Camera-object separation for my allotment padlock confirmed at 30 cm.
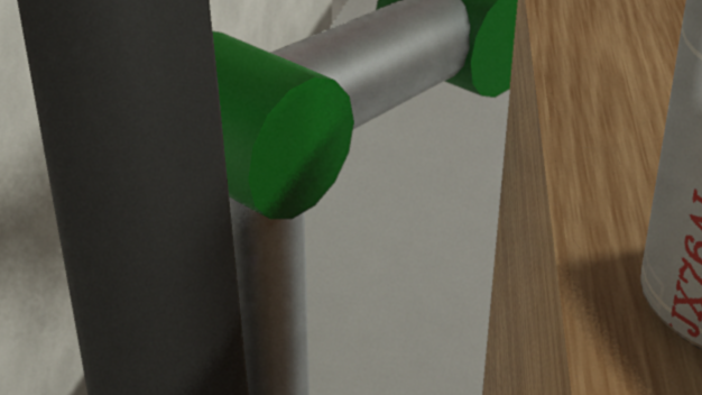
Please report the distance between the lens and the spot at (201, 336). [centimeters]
roughly 56.8 cm
